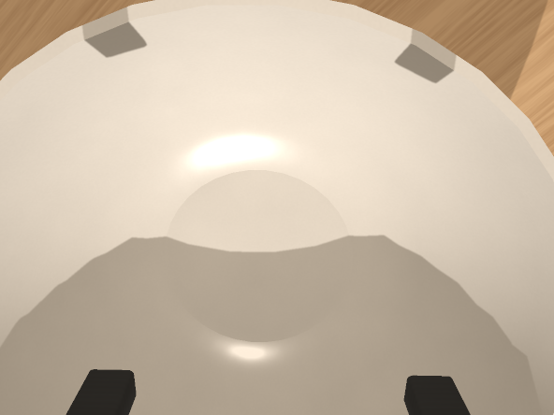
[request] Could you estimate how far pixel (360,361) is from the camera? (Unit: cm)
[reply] Roughly 19.7 cm
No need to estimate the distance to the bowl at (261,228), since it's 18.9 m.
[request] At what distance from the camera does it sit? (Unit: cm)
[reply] 18.9 m can't be right. It looks like about 18.9 cm.
